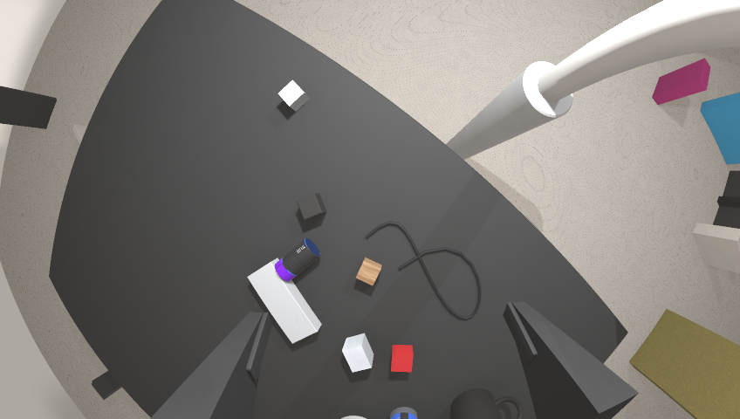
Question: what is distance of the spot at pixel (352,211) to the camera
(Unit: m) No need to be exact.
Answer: 0.41 metres

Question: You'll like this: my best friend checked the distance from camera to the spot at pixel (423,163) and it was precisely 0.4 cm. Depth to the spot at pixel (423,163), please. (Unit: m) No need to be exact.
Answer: About 0.4 metres, going by the photo. Is 0.4 cm a typo?

